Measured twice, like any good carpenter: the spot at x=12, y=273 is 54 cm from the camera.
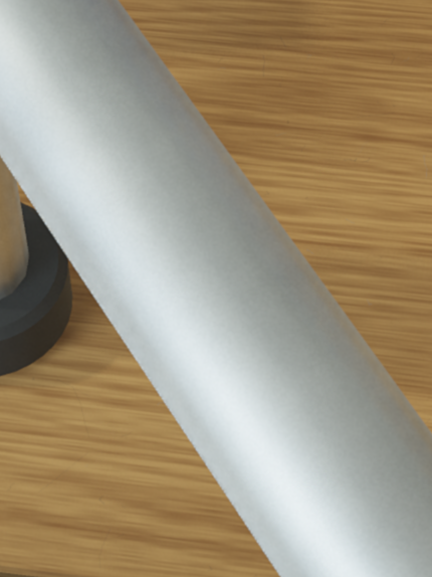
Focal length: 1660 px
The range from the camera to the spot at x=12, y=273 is 54 cm.
